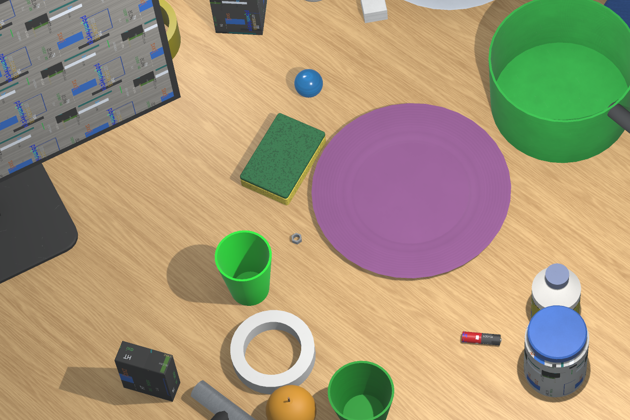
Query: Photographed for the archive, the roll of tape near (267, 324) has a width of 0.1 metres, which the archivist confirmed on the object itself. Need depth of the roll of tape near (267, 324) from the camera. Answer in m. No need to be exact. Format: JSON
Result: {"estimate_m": 2.7}
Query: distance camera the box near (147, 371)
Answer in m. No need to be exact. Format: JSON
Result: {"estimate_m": 2.7}
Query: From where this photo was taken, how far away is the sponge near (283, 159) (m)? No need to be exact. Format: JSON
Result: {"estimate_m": 2.8}
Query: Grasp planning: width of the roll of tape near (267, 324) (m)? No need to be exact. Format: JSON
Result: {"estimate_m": 0.1}
